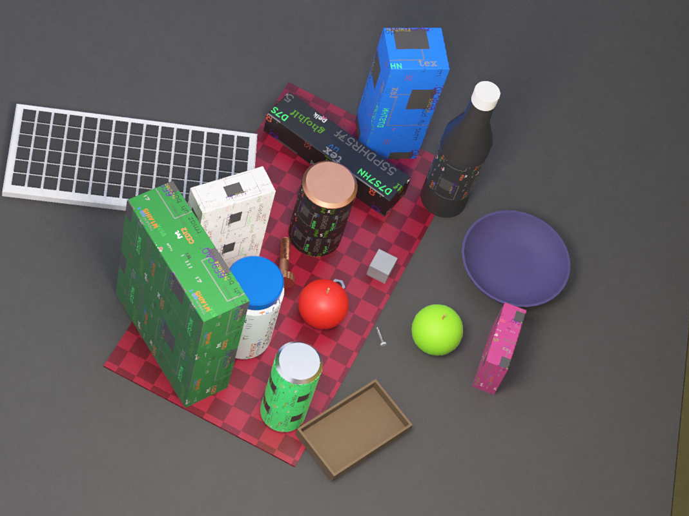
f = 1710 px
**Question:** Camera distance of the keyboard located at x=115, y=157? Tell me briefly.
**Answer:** Roughly 210 cm from the viewpoint.

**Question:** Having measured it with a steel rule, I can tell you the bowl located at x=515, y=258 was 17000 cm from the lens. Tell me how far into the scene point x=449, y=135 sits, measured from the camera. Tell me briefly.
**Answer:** It's about 204 cm away.

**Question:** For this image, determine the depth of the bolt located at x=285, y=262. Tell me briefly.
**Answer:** 206 cm.

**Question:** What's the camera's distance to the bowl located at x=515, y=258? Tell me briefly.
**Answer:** Roughly 215 cm. The 17000 cm figure must have the wrong number or unit.

